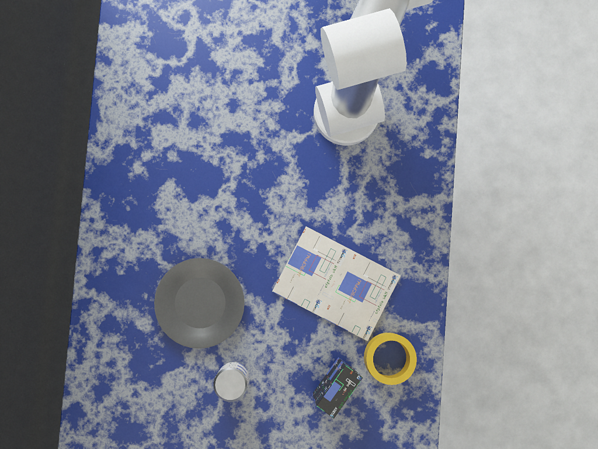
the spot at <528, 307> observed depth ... 236 centimetres.
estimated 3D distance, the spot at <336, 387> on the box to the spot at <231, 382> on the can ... 21 centimetres.
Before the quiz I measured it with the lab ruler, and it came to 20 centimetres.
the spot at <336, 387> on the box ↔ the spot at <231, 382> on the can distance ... 20 centimetres.
